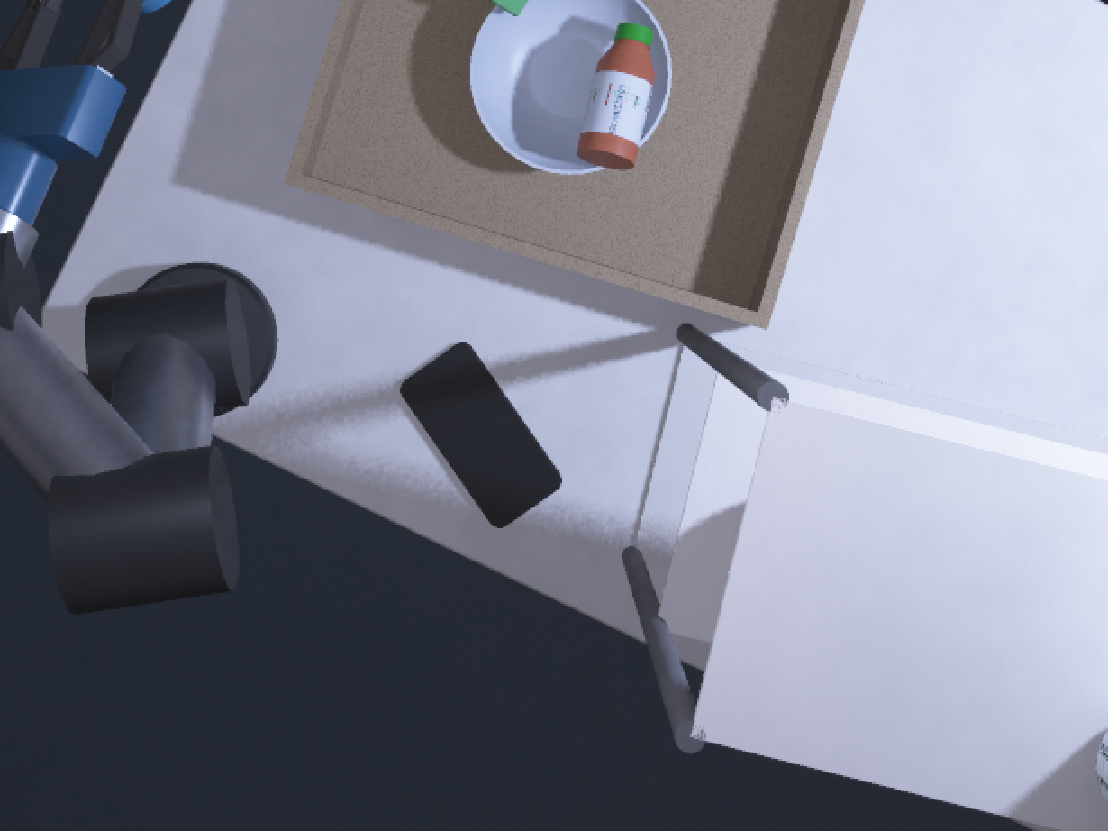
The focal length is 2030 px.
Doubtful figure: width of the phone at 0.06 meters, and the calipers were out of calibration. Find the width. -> Looks like 0.07 meters.
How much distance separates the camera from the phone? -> Looks like 1.67 meters.
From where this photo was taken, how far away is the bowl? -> Roughly 1.68 meters.
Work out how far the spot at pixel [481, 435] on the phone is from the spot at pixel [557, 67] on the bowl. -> About 0.31 meters.
